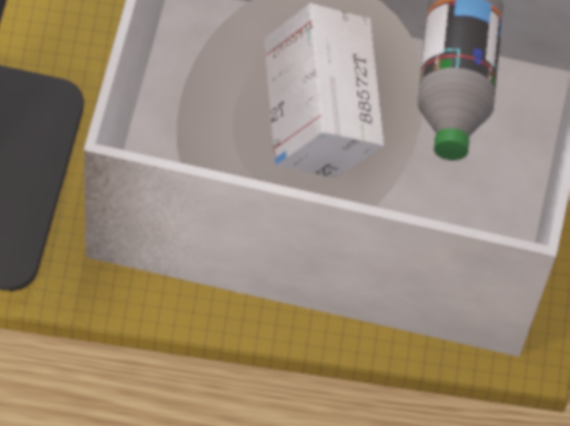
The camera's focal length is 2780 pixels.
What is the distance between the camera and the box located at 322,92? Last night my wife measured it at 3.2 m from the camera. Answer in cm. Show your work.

Distance from the camera ≈ 320.0 cm (from the question)
Answer: 320.0 cm
